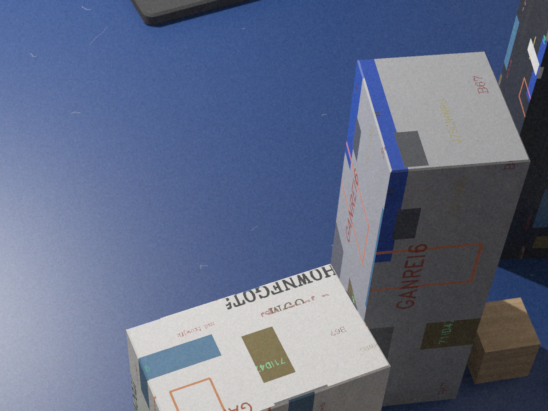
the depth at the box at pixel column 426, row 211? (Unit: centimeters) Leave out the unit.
52.7
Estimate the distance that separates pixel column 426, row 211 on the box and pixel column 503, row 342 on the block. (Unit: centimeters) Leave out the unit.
16.4
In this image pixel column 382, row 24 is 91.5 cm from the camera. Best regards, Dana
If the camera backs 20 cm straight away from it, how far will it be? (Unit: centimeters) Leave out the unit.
111.5
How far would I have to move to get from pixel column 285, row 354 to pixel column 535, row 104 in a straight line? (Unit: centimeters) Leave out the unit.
24.2
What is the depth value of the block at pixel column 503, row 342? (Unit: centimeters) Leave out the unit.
66.4
